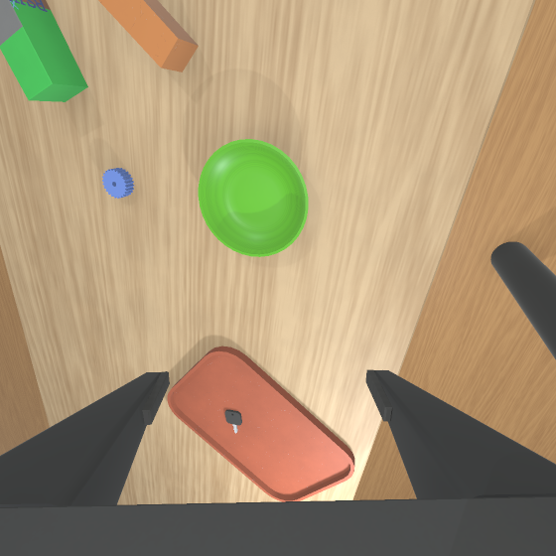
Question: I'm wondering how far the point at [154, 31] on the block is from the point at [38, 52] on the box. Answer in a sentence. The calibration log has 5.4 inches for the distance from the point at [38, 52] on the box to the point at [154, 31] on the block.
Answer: The 3D distance between the point at [38, 52] on the box and the point at [154, 31] on the block comes to 5.4 inches.

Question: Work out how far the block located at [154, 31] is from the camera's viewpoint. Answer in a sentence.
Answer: Along the camera's viewing axis, the block located at [154, 31] is 12.8 inches out.

